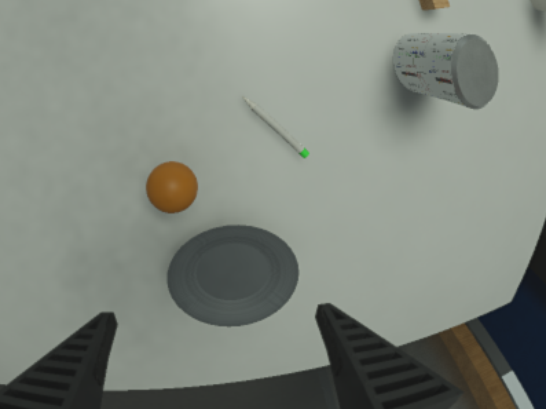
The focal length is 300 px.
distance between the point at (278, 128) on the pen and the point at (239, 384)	92.3 inches
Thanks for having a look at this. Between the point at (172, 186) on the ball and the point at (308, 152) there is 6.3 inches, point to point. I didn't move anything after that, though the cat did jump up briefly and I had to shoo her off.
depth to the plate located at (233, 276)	16.2 inches
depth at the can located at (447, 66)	9.2 inches
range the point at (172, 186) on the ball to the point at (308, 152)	6.3 inches
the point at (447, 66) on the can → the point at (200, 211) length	12.5 inches
